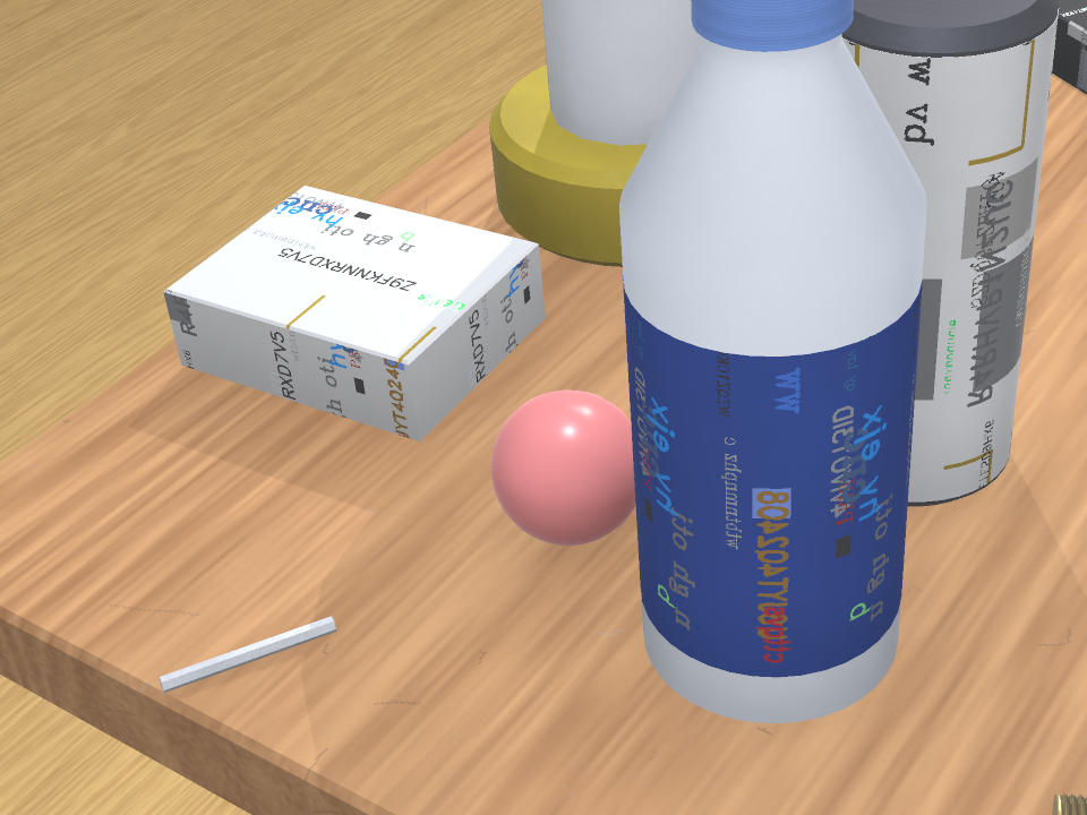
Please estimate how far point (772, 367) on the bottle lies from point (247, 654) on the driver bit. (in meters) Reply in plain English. Just about 0.16 metres.
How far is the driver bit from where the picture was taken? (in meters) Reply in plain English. I'd estimate 0.416 metres.
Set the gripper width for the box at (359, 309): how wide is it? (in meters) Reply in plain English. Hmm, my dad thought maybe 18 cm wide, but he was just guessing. My estimate is 0.099 metres.
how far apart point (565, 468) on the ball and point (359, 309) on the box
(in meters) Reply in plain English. About 0.102 metres.
